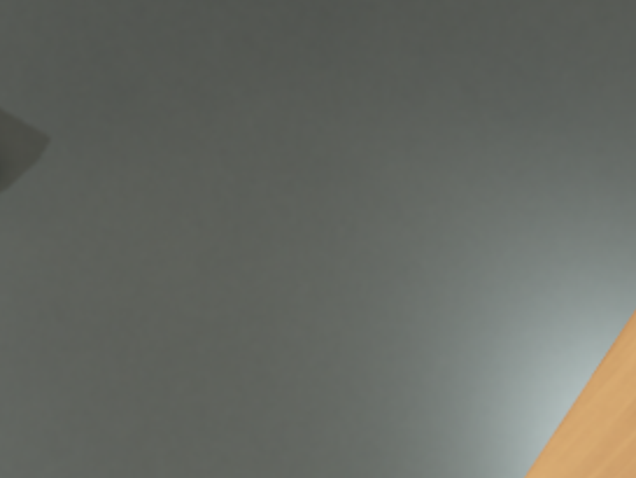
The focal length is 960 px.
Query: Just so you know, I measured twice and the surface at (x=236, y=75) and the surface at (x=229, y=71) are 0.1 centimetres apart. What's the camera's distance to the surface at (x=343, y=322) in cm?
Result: 13.6 centimetres.
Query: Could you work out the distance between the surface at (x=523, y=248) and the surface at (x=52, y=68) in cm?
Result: 6.5 centimetres.
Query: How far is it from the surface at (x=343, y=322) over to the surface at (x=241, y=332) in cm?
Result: 1.5 centimetres.
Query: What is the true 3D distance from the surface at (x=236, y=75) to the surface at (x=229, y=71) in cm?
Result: 0.1 centimetres.
